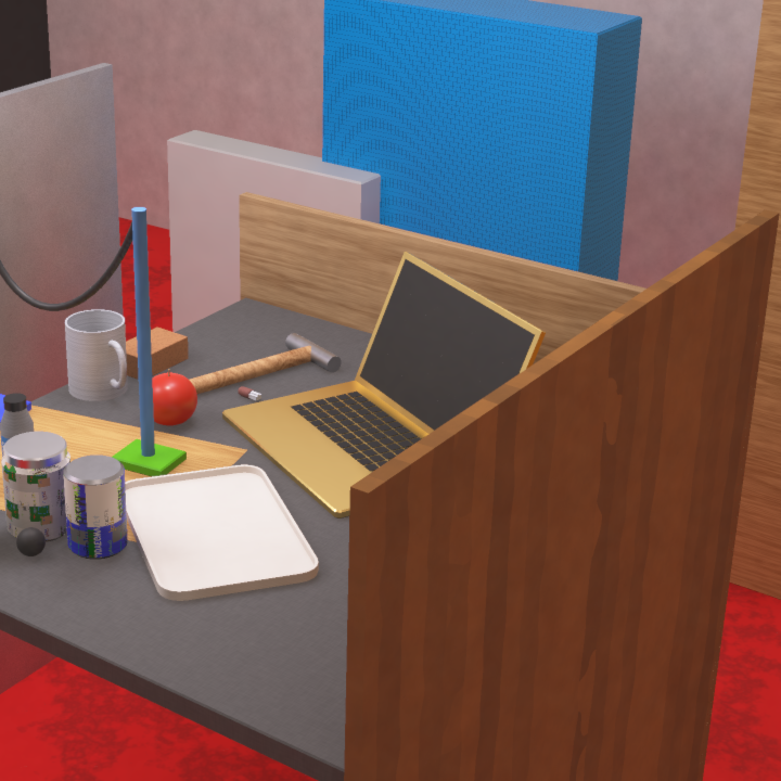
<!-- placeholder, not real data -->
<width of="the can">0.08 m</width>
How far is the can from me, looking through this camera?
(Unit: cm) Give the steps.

Physical size ≈ 7.1 cm
Edge pixels: (66, 508), (124, 505)
Apparent size = √((124 − 66)² + (508 − 505)²) = 58 px
Focal length ≈ 1650 px
Distance from the camera = focal length × physical size / apparent size = 1650 × 7.1 / 58 = 202.0 cm
